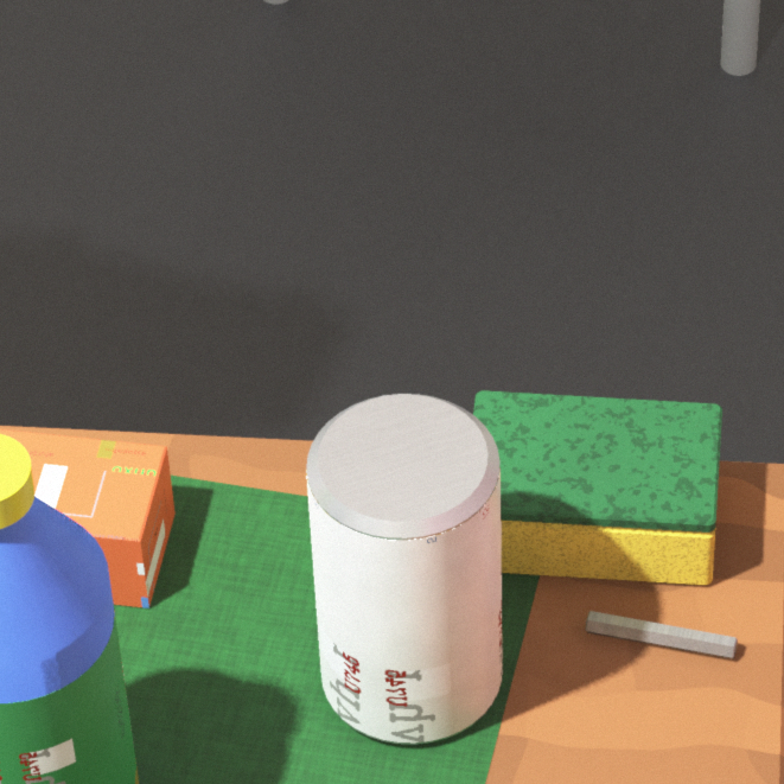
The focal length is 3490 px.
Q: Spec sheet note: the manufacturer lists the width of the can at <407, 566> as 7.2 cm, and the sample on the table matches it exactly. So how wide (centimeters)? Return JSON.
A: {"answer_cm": 7.2}
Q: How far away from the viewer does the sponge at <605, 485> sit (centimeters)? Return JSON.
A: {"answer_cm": 142.7}
